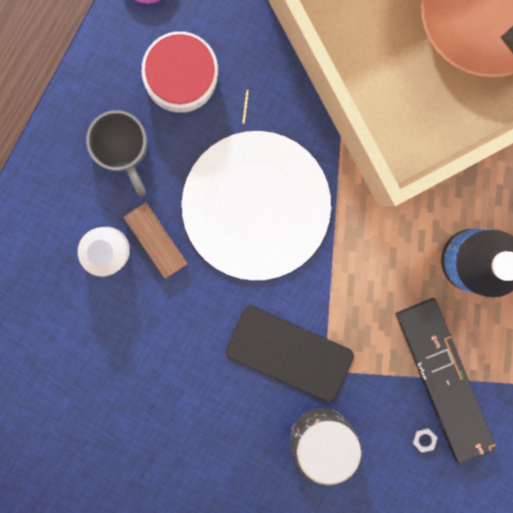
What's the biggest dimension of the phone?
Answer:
0.5 ft
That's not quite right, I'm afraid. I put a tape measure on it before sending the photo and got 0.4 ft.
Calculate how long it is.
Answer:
0.4 ft
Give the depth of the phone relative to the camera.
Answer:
7.2 ft
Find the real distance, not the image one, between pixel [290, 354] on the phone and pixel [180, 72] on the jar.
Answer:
1 ft
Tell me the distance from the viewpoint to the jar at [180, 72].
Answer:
6.8 ft
